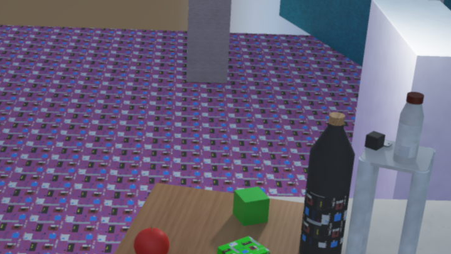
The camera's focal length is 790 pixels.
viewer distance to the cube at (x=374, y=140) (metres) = 1.49
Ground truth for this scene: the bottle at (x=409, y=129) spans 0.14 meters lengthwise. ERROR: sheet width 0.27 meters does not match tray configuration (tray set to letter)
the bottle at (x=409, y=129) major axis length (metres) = 0.14
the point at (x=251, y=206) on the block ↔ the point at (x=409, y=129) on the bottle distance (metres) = 0.45
